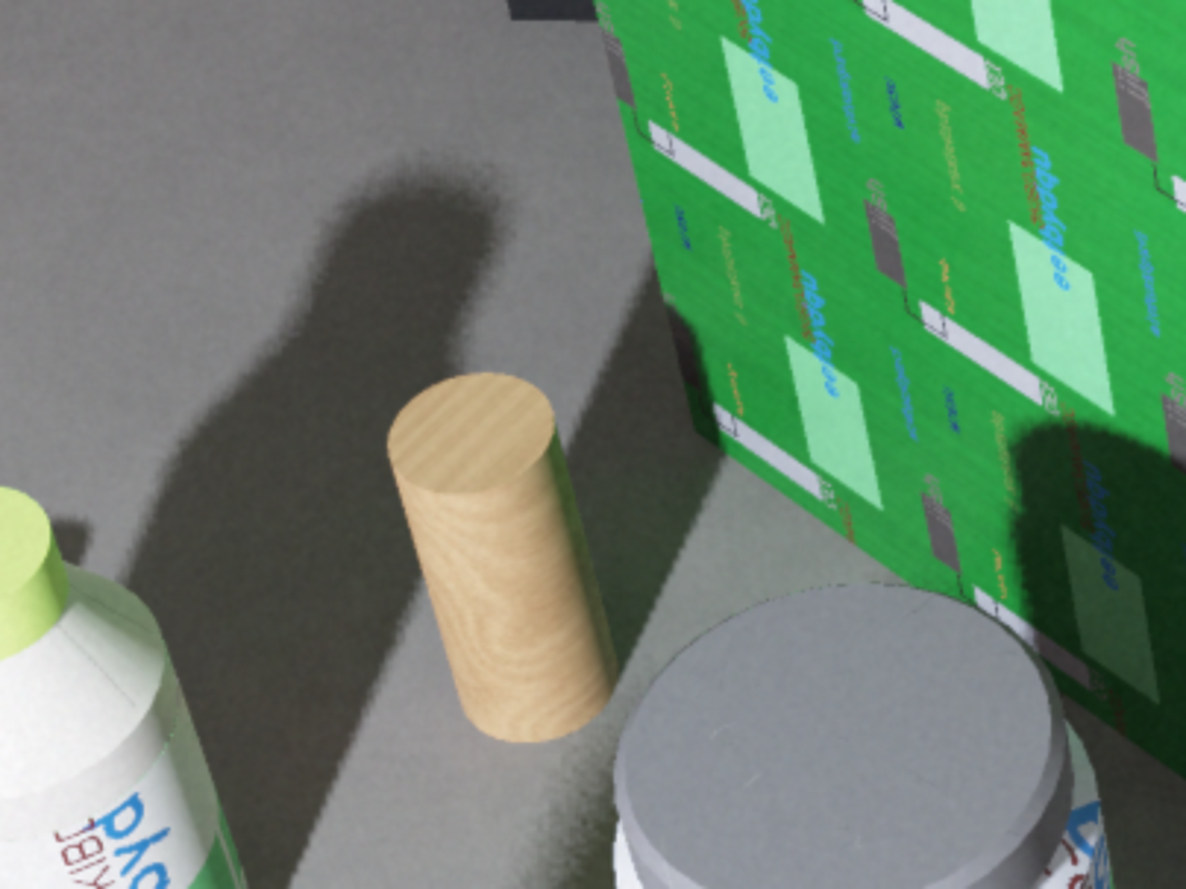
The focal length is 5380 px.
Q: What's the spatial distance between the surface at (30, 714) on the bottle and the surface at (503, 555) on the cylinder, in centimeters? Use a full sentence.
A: The surface at (30, 714) on the bottle and the surface at (503, 555) on the cylinder are 10 cm apart.
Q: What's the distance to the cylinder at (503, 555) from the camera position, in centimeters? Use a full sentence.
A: The cylinder at (503, 555) sits 97 cm from the camera.
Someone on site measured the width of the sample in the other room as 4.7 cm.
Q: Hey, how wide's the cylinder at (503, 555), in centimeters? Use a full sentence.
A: Edge to edge, the cylinder at (503, 555) spans 2.9 cm.
